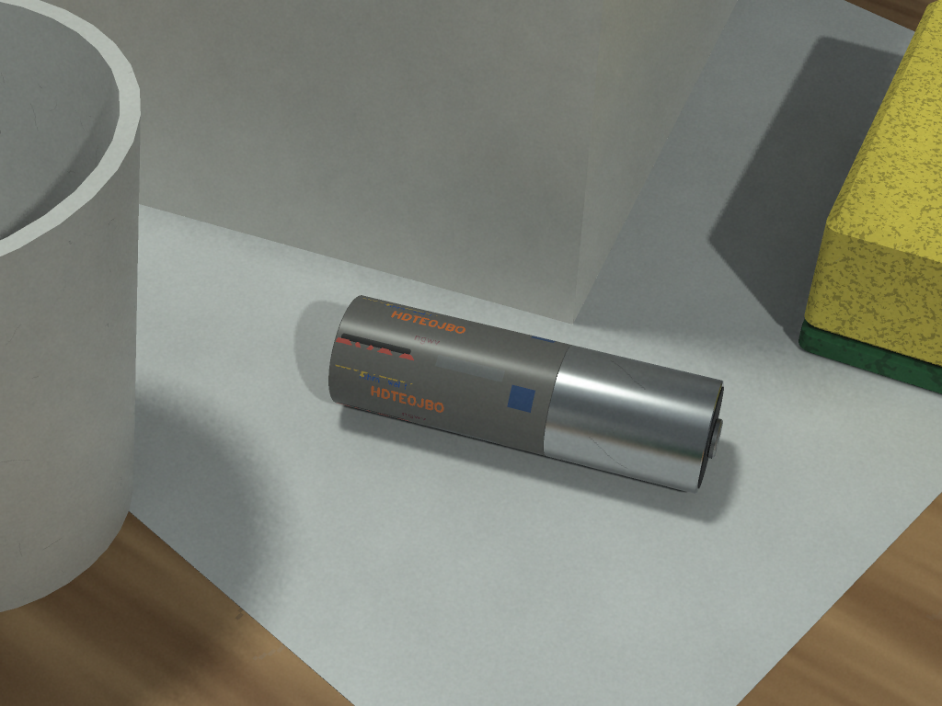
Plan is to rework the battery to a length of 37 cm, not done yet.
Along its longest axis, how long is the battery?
7.1 cm
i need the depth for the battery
27.4 cm
